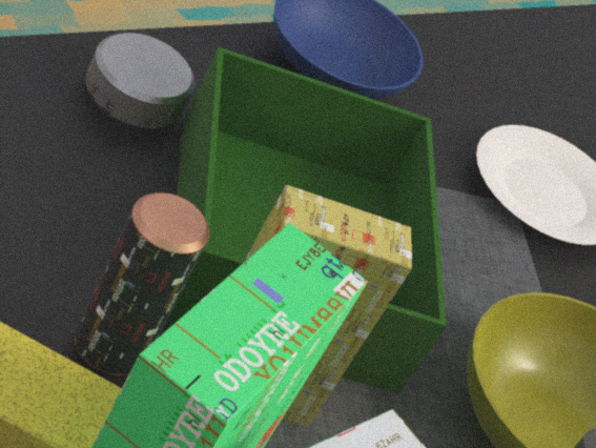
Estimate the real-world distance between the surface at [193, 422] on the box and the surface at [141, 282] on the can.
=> 219 mm
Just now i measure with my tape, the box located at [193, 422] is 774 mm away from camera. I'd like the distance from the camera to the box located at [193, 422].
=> 774 mm
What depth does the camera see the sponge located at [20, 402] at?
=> 930 mm
